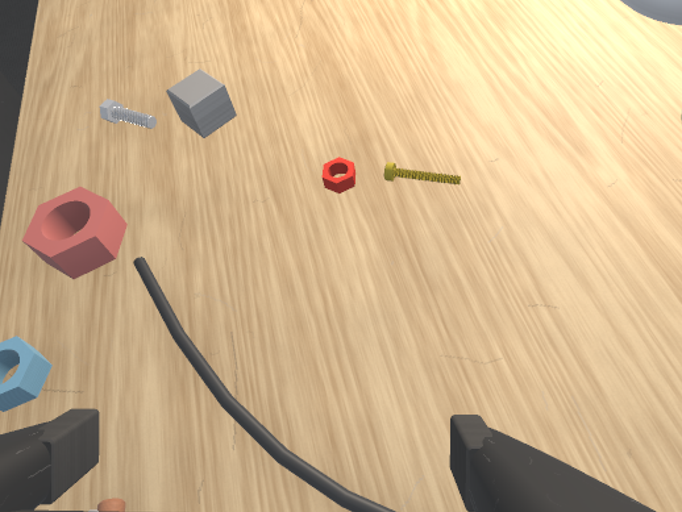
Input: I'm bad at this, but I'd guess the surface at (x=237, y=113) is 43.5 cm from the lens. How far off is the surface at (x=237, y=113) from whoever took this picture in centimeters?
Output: 32.7 cm.
